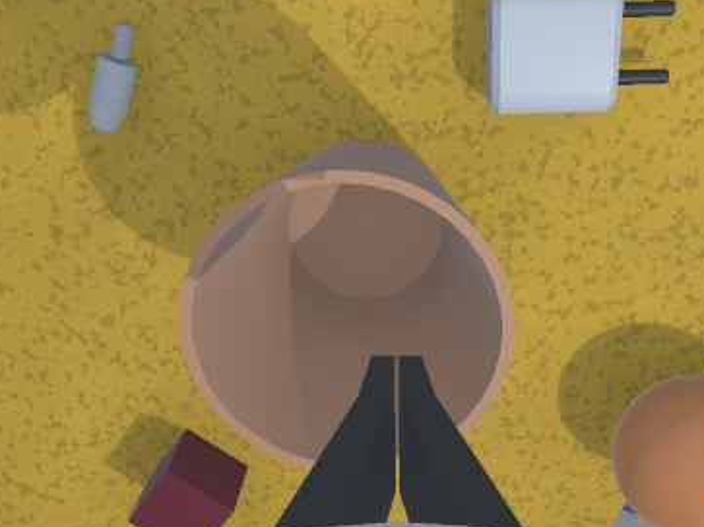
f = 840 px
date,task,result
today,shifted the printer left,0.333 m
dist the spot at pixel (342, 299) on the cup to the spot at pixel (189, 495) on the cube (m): 0.089
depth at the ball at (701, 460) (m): 0.25
